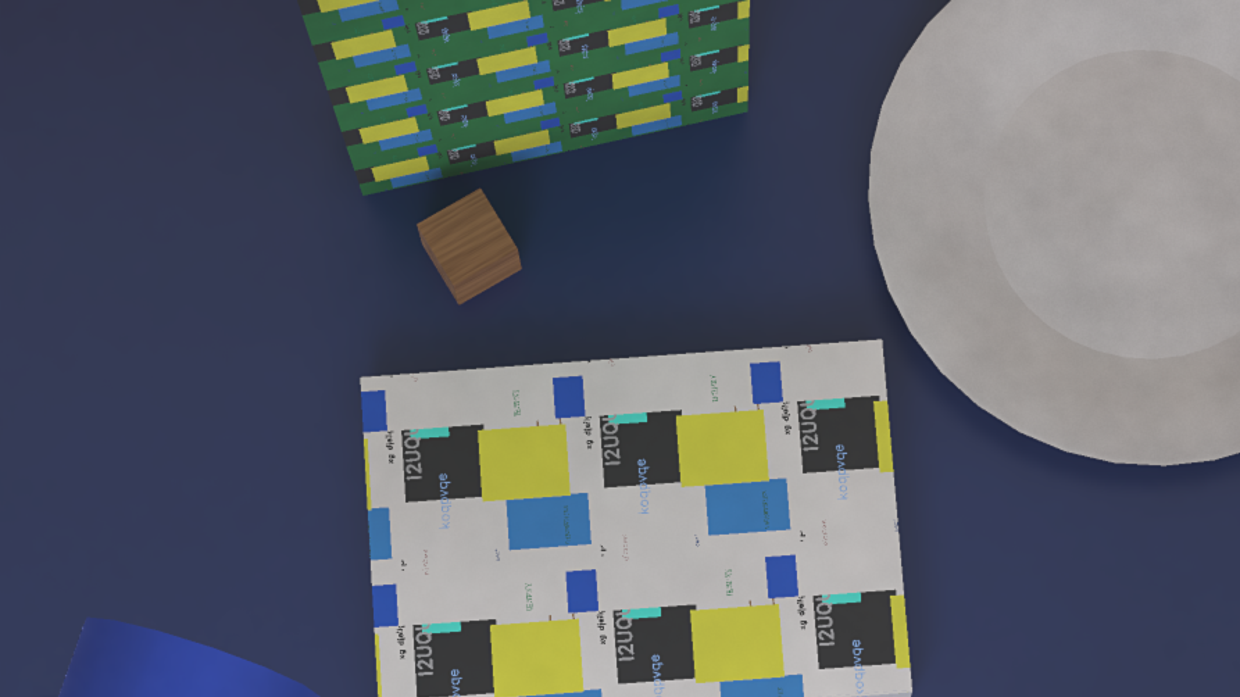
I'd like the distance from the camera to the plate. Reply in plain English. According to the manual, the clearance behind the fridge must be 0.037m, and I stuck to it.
I'd say 1.73m.
